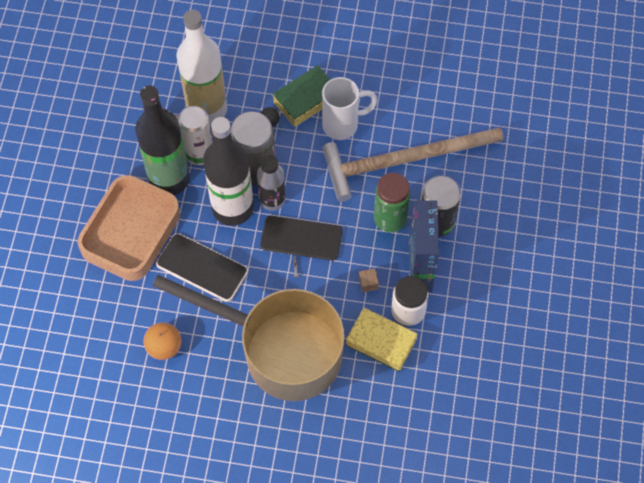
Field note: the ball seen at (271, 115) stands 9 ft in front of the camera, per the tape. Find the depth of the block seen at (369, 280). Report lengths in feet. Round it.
9

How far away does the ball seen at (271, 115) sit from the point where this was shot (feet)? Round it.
9

